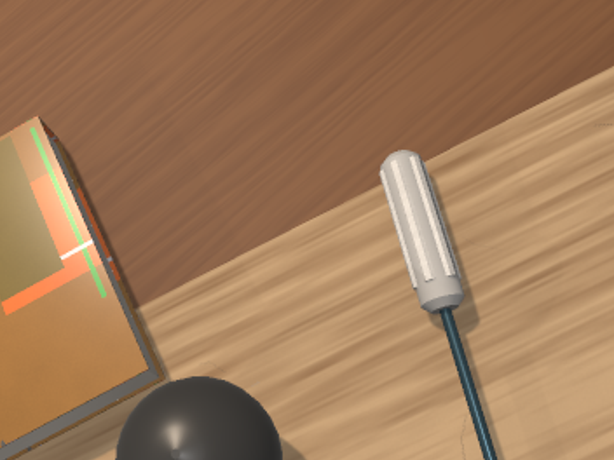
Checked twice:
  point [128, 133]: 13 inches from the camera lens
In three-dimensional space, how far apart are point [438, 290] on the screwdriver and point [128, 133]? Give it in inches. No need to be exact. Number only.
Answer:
6
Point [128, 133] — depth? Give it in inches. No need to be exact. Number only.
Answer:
13
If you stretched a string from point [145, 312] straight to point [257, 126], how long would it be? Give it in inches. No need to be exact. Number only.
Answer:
4
